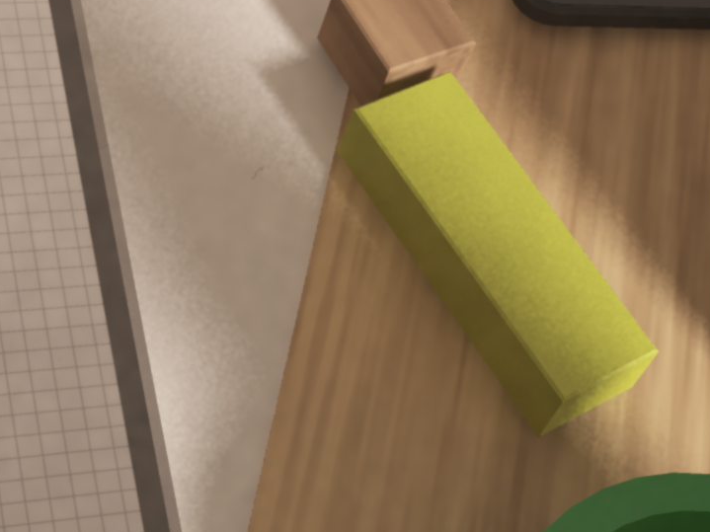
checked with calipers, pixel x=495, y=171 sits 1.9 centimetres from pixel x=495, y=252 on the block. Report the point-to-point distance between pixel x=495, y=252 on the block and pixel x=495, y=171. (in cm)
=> 1.9
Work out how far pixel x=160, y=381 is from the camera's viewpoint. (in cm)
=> 35.3
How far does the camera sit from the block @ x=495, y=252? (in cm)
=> 36.6
